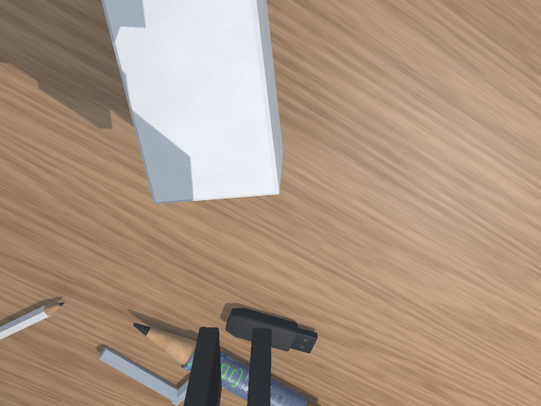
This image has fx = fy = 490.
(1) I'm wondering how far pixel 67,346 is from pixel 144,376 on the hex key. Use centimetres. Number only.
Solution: 4.7
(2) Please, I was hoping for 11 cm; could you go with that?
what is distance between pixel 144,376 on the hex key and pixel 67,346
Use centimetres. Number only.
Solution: 4.7
